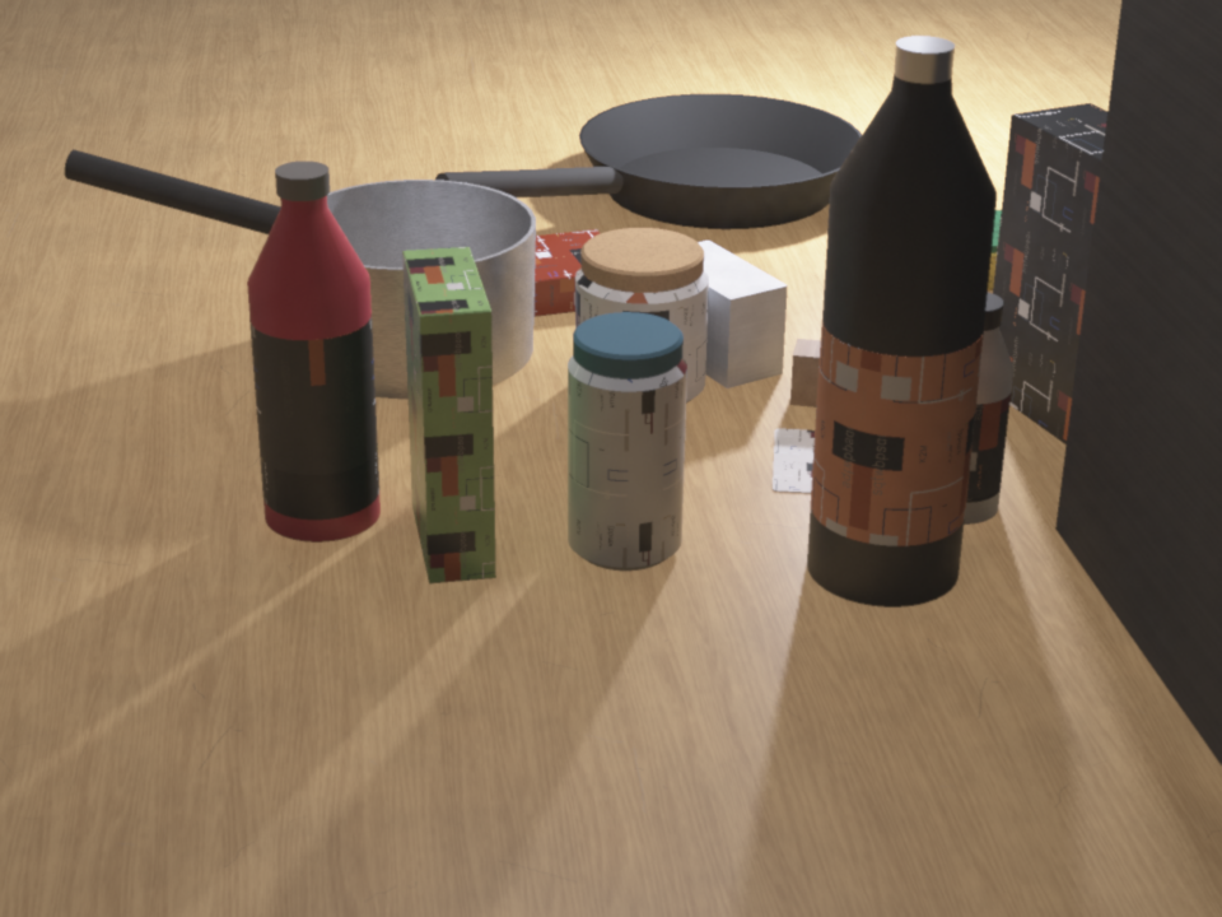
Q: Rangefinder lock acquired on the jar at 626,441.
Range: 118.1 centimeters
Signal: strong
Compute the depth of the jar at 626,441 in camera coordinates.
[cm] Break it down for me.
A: Depth = 118.1 cm (from the question)
No estimate is needed, so the answer is 118.1 cm.
